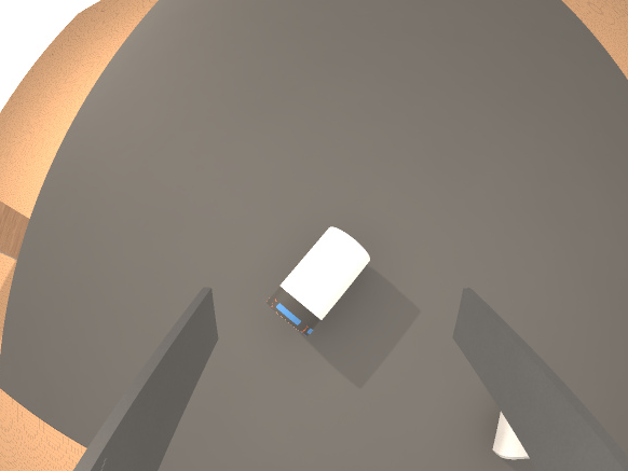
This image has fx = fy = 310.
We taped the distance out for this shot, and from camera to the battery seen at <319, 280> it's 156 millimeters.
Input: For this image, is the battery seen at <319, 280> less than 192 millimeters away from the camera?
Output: yes
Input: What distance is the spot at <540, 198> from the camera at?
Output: ~181 millimeters
